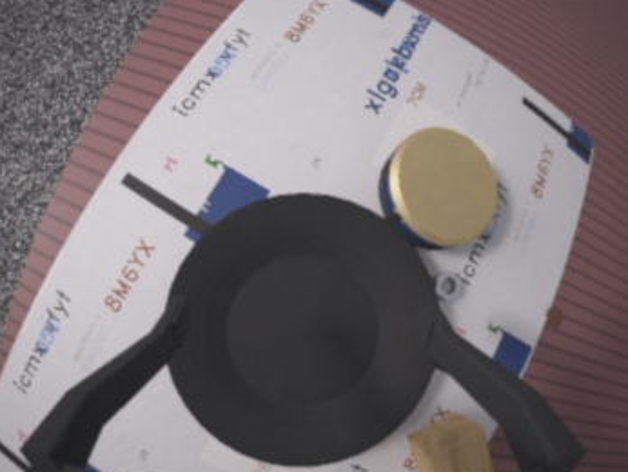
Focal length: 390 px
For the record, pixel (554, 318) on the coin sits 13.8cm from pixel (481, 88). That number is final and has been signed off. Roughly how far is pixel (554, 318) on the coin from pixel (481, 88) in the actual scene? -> 13.8cm
